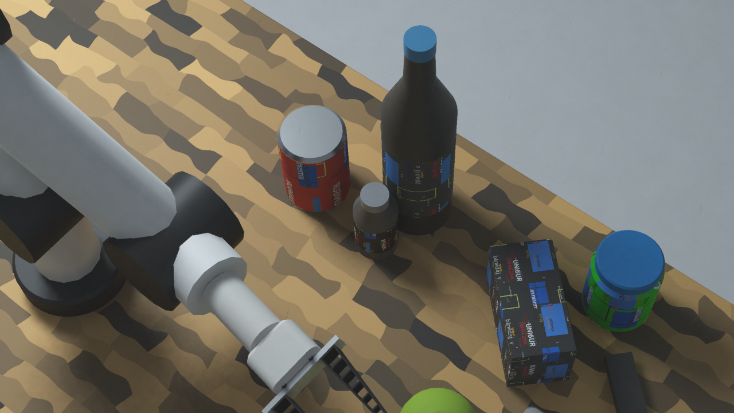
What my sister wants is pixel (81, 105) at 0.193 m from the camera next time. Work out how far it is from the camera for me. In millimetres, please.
1441
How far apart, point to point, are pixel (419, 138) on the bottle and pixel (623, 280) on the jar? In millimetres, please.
245
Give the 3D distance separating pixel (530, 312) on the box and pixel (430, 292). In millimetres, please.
136
